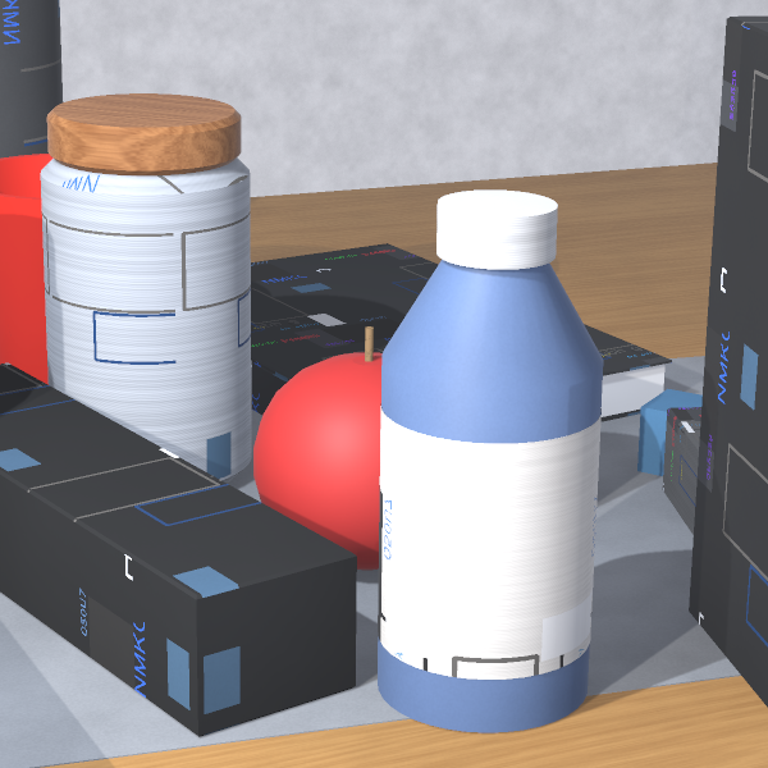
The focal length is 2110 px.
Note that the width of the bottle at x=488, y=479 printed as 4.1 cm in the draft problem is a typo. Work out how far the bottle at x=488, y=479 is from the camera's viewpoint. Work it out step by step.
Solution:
Real size ≈ 5.6 cm
Edge pixels: (380, 456), (599, 465)
Apparent size = √((599 − 380)² + (465 − 456)²) = 219 px
Distance = focal length × real size ÷ apparent size = 2110 × 5.6 ÷ 219 = 54.0 cm
